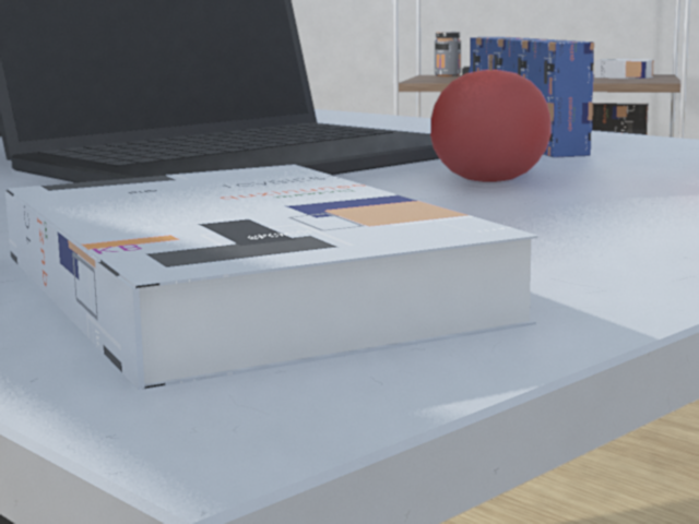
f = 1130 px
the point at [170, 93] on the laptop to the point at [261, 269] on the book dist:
0.598 metres
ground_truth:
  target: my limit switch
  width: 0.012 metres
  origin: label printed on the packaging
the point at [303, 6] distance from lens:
4.274 metres
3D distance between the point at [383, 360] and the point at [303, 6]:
4.031 metres
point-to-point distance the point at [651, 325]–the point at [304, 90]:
0.658 metres
